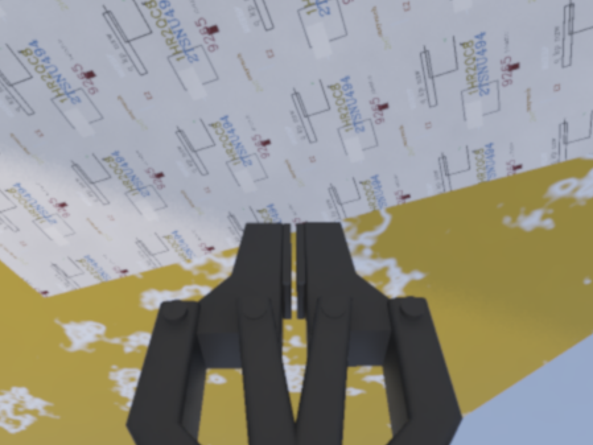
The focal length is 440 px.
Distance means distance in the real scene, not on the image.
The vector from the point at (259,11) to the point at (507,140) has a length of 12 cm.
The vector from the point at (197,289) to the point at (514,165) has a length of 18 cm.
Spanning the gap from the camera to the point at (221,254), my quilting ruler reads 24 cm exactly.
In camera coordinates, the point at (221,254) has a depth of 24 cm.
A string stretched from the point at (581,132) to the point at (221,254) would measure 18 cm.
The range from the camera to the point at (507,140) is 19 cm.
